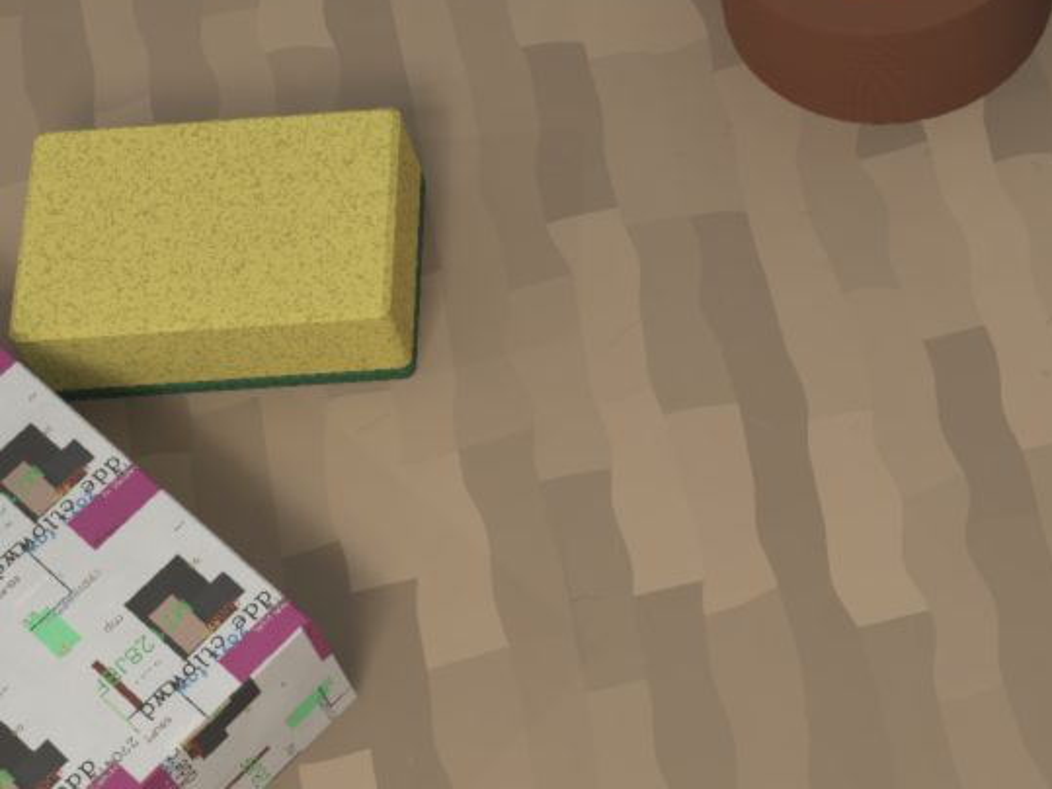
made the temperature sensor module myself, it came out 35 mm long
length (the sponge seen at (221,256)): 118 mm
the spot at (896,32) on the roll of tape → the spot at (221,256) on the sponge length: 208 mm
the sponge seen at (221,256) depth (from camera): 810 mm
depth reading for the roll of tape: 821 mm
